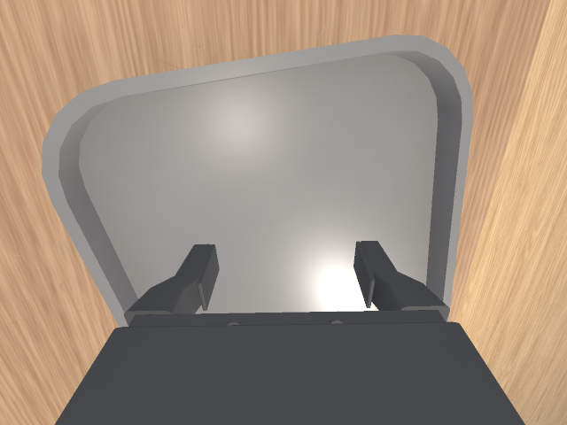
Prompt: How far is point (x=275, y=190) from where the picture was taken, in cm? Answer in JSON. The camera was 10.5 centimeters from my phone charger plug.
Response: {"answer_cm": 17.8}

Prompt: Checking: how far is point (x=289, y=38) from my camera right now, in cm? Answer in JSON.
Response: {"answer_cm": 14.9}

